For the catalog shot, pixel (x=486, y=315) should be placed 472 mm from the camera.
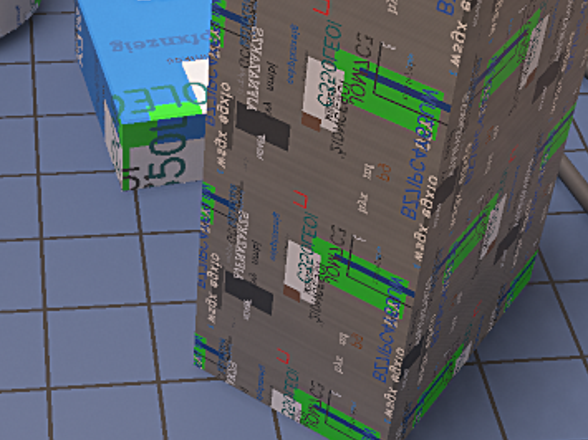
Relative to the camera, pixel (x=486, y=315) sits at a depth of 398 mm.
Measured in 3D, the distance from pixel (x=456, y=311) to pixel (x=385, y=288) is 41 mm.
